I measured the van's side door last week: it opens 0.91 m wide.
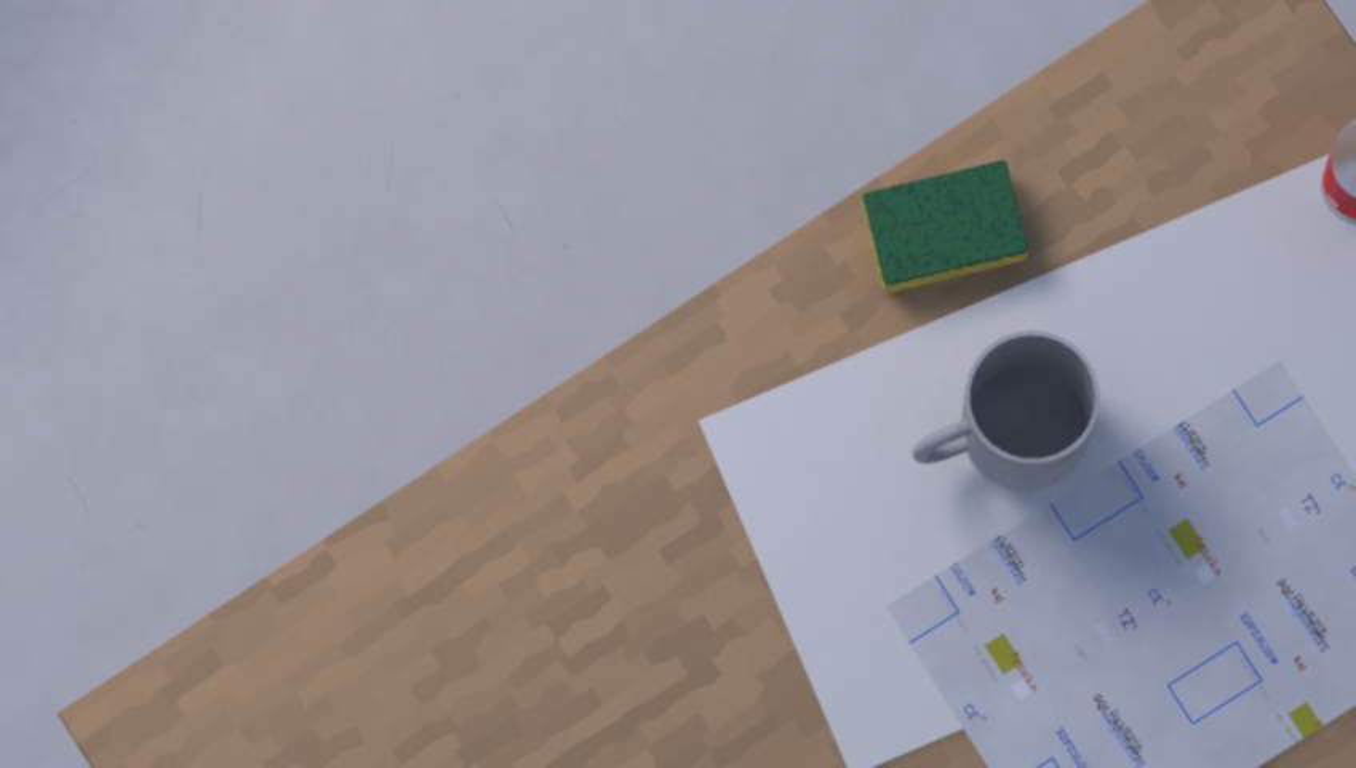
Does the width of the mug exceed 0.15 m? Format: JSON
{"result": false}

